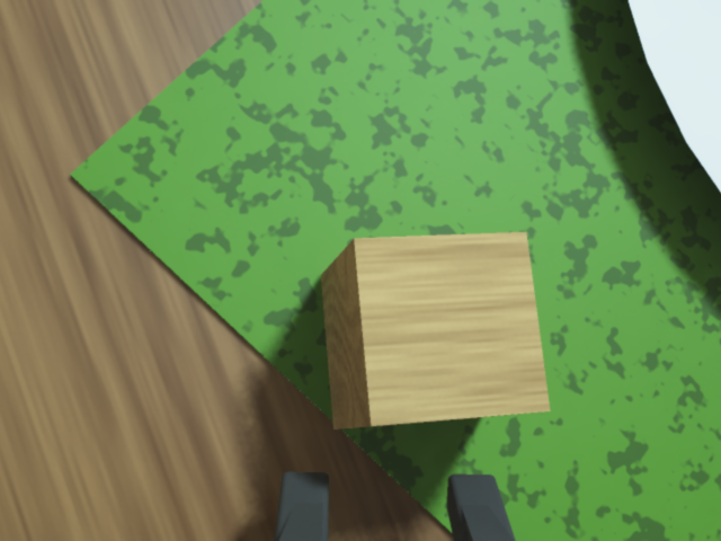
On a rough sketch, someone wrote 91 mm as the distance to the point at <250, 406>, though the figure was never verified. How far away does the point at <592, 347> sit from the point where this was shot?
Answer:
187 mm
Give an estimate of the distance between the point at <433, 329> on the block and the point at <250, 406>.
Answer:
46 mm
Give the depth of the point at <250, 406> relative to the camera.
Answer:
169 mm
